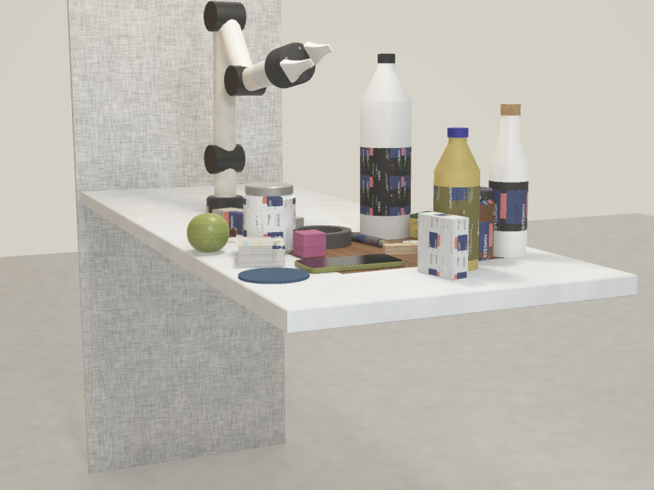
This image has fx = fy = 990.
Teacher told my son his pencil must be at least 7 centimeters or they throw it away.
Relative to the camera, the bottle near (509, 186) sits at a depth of 148 centimeters.
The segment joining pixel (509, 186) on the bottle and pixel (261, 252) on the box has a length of 39 centimeters.
